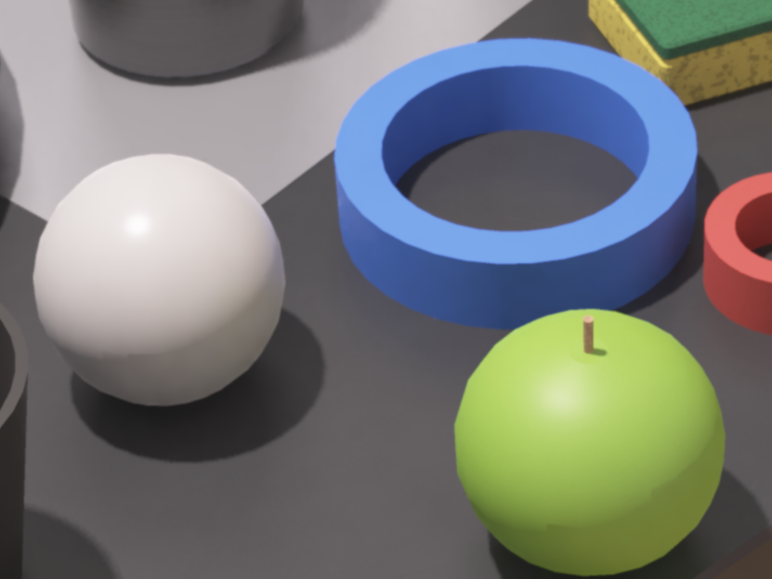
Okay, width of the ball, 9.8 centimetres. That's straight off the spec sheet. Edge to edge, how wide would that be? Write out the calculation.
Physical size ≈ 9.8 cm (as stated)
So the width is 9.8 cm.
